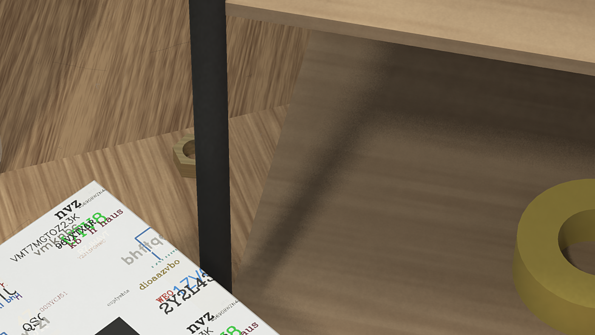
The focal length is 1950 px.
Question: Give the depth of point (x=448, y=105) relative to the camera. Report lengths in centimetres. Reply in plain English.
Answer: The camera is 79.3 cm from point (x=448, y=105).

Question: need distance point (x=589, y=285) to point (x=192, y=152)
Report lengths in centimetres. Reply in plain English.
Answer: Just about 17.2 cm.

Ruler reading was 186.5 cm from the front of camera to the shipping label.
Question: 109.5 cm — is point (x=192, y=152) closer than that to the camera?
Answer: Yes

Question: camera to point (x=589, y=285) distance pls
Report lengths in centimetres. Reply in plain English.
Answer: Close to 70.8 cm.

